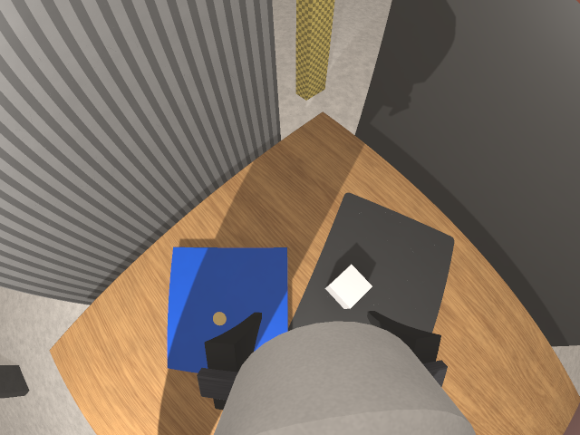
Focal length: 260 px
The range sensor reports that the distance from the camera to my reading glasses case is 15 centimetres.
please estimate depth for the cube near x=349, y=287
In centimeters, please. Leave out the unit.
39.4
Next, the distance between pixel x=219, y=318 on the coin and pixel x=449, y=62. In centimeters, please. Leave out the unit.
72.6
